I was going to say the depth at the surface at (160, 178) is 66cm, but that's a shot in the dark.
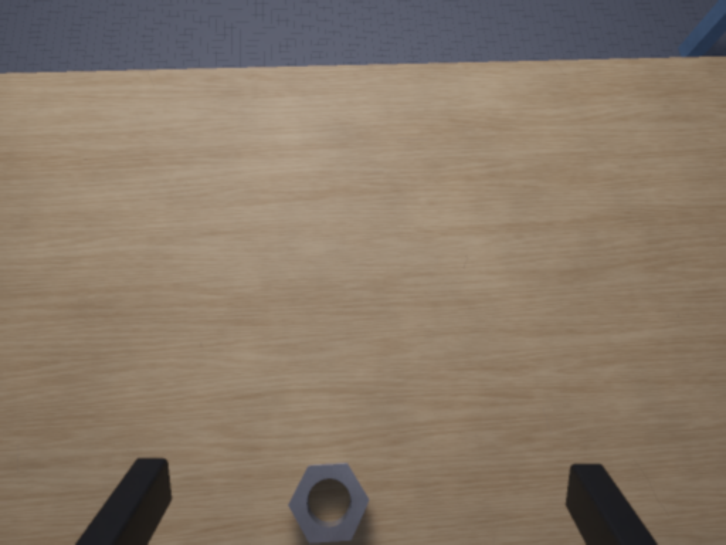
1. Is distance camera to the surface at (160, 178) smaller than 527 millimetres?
yes
